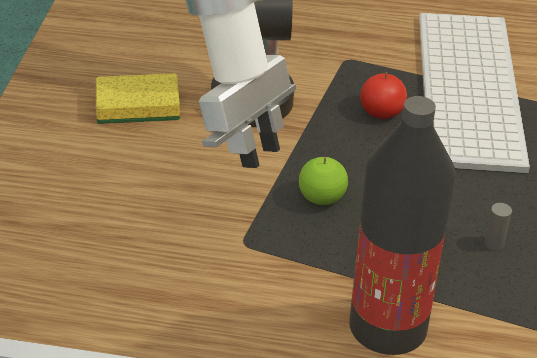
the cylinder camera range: 134 cm
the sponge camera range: 155 cm
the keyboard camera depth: 158 cm
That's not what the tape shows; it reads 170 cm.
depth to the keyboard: 170 cm
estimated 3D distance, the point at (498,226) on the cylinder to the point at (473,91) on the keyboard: 32 cm
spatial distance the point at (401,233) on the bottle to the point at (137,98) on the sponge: 58 cm
